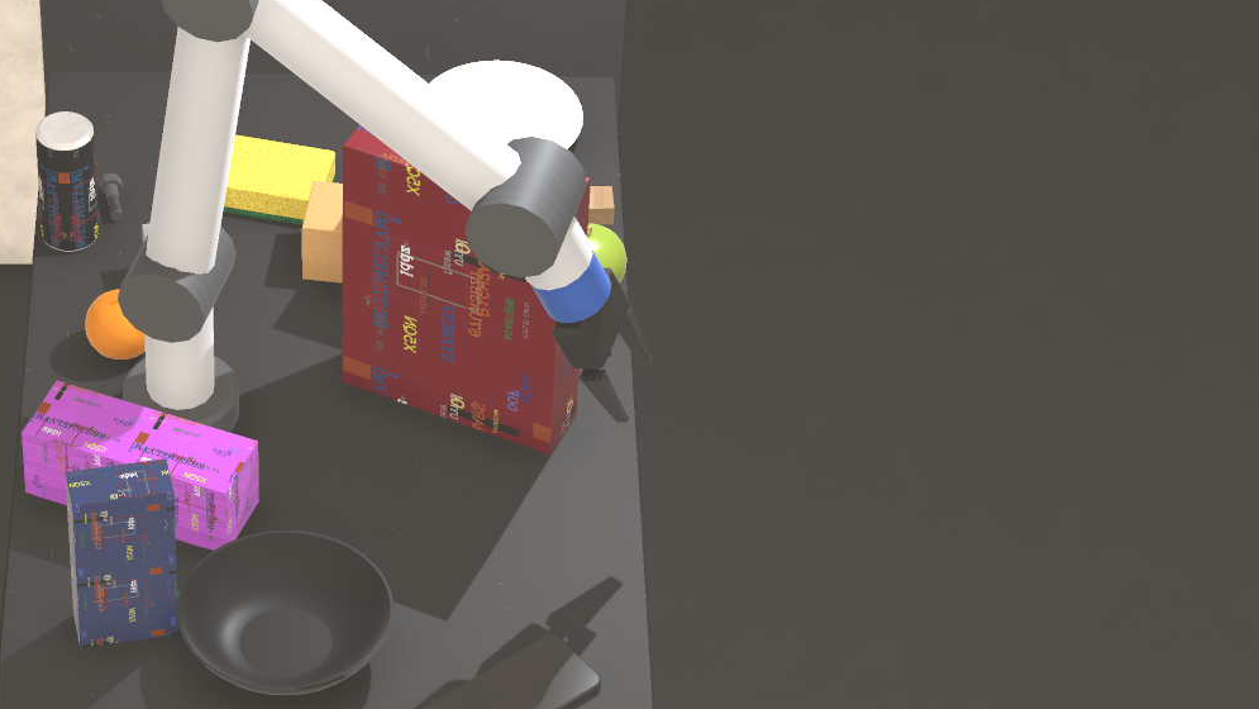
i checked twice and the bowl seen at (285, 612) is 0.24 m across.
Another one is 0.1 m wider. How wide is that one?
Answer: That comes to 0.34 m.
